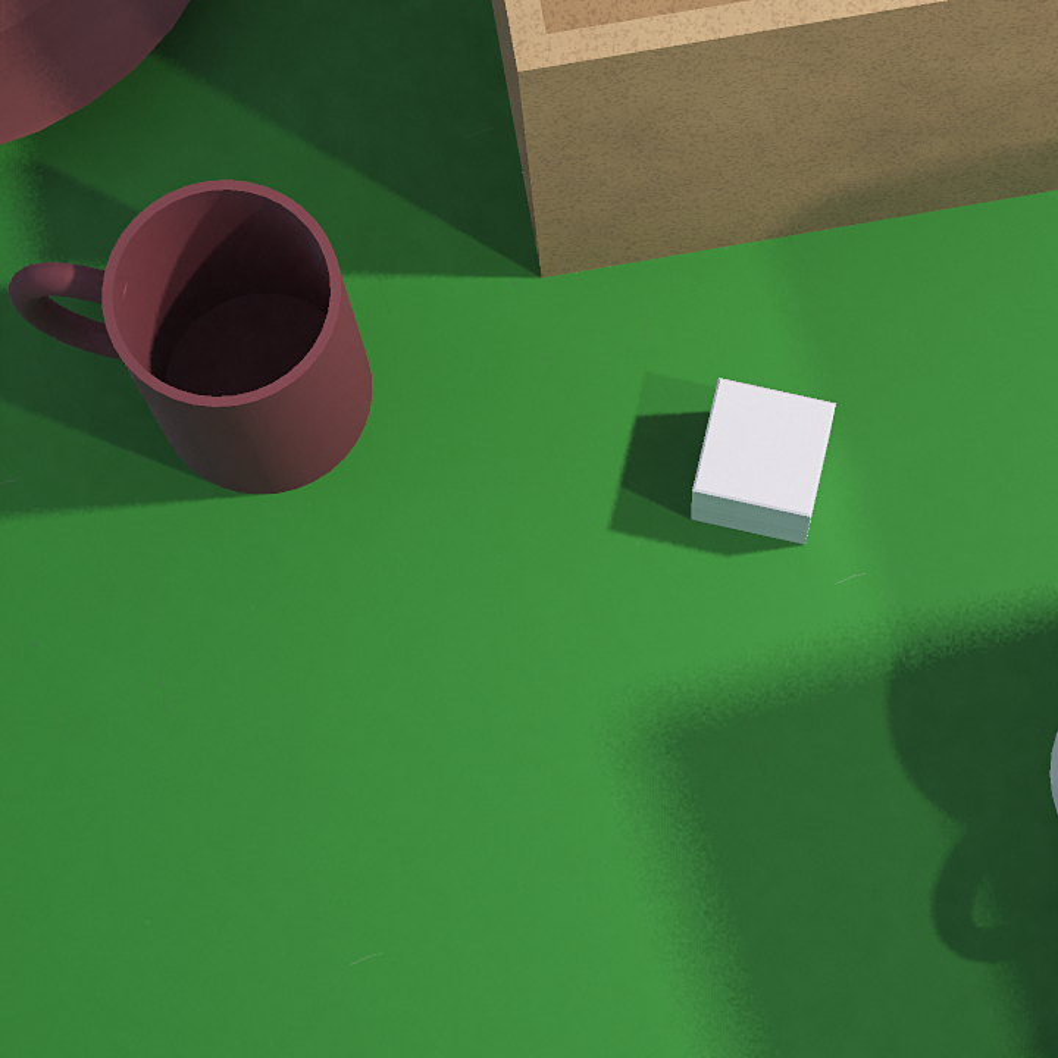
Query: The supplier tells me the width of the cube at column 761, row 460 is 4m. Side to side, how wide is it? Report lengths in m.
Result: I think there's been a mix-up: it looks like 0.037m, not 4m.
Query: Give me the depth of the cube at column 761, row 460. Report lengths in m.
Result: 0.921m
